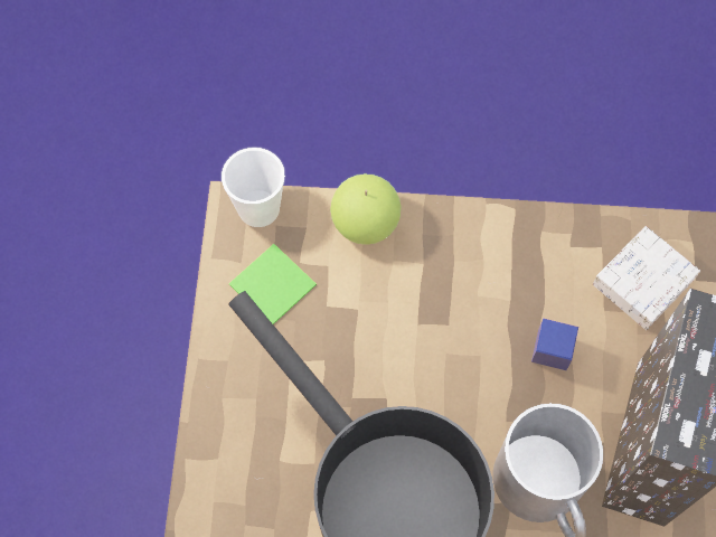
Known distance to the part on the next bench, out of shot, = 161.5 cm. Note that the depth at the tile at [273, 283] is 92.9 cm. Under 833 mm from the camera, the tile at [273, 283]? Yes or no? No
